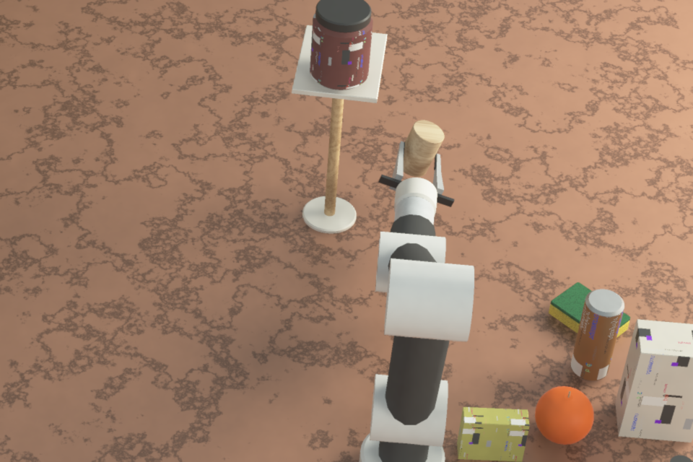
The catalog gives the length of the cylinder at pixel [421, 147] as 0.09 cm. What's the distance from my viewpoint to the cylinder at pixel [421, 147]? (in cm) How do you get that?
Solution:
0.09 cm can't be right, so I'll go by the picture.
Real size ≈ 8.6 cm
Opposite edges: (407, 174), (433, 123)
Size in the image = √((433 − 407)² + (174 − 123)²) = 57 px
Focal length ≈ 1570 px
Distance = focal length × real size / size in the image = 1570 × 8.6 / 57 = 236.9 cm
